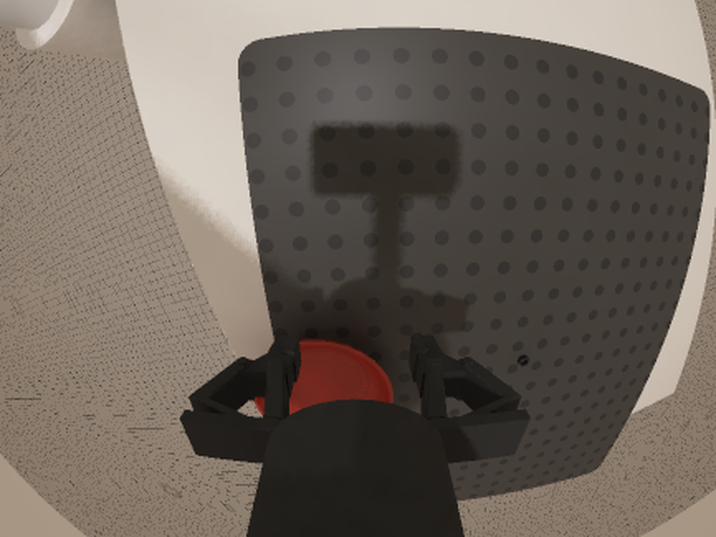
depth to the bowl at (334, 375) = 11 in.
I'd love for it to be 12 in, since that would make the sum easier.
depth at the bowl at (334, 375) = 11 in.
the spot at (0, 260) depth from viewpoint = 40 in.
